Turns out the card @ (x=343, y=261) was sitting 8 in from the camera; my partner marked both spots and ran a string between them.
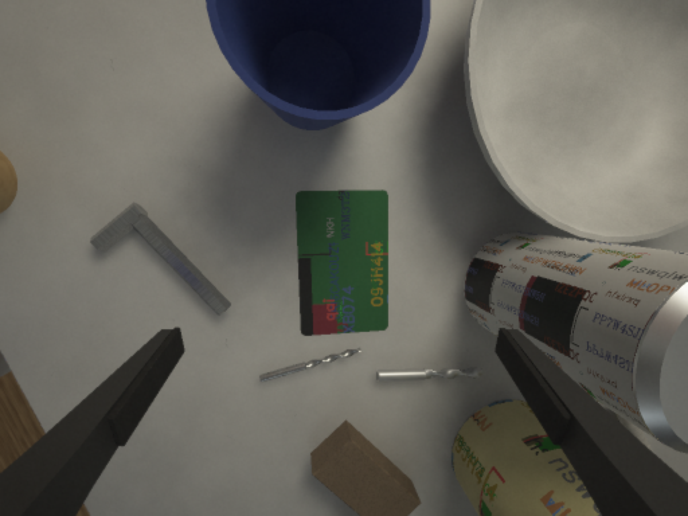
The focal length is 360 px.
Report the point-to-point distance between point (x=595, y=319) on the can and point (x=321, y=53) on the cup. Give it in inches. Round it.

I get 7 in.

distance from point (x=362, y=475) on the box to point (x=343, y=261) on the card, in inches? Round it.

I get 5 in.

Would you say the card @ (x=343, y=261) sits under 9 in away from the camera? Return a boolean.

True

